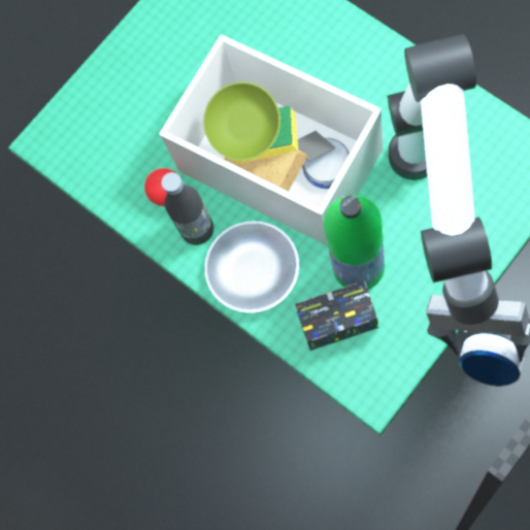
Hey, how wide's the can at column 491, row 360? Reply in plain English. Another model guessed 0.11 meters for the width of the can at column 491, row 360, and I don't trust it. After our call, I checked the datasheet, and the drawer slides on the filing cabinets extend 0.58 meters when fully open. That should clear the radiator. Just about 0.08 meters.
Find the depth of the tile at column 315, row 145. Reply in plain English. I'd estimate 1.98 meters.
